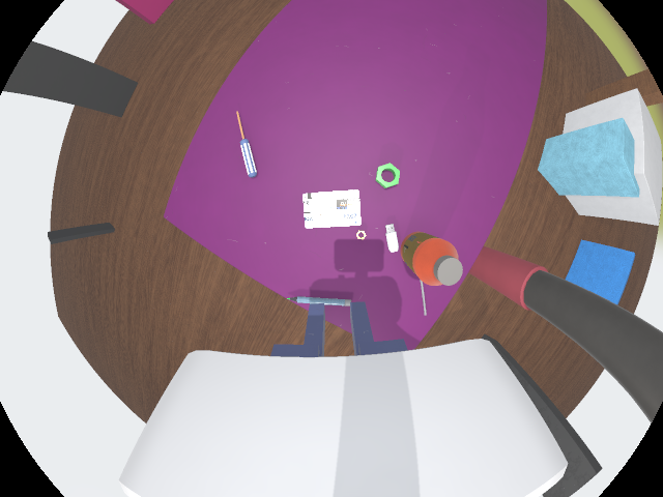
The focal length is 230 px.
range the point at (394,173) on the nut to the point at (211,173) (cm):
30.6
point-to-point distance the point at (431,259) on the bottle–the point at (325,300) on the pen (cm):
18.6
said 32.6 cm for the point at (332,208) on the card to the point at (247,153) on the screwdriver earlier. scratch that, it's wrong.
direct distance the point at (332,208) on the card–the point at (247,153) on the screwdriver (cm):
16.3
